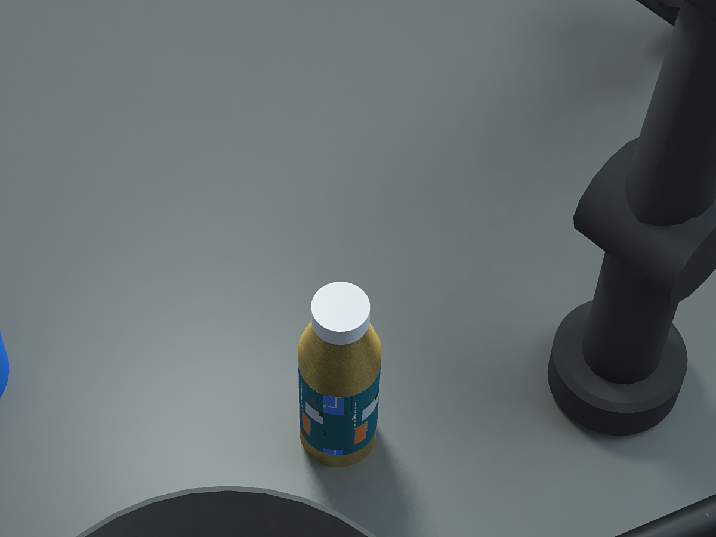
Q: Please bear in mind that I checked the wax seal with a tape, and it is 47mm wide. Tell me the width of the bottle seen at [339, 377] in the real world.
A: approximately 43mm
